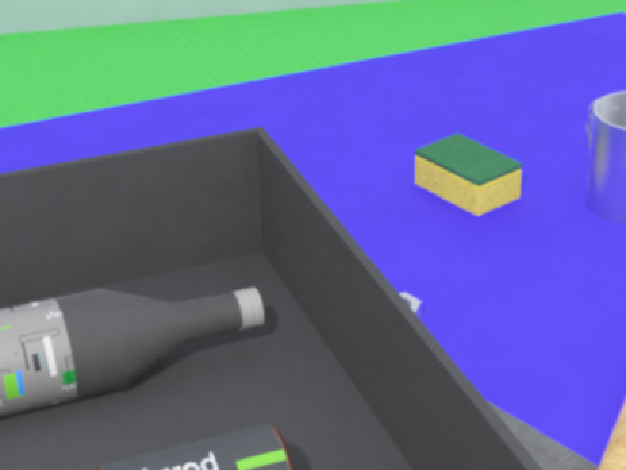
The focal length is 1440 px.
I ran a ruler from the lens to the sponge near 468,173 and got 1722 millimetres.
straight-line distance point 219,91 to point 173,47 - 2945 millimetres
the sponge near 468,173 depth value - 1722 millimetres
